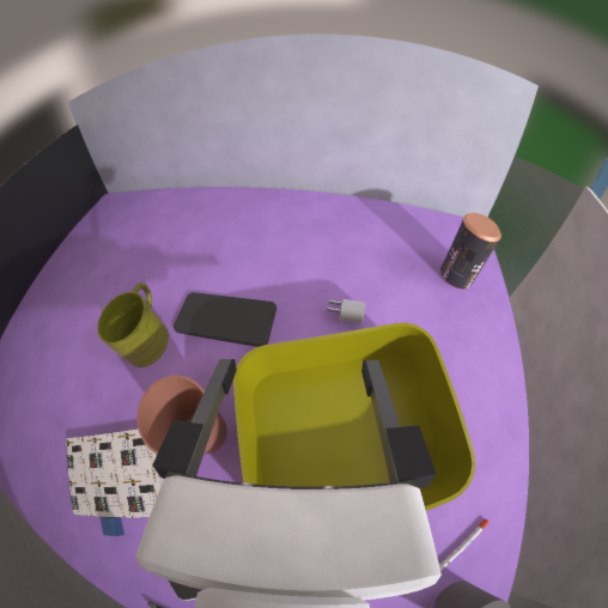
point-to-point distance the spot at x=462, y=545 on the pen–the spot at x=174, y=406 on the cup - 0.392 m
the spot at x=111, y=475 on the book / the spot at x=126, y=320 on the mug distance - 0.238 m
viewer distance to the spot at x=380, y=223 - 0.519 m
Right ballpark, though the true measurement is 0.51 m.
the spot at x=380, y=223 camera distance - 0.51 m
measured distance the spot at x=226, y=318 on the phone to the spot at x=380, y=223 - 0.342 m
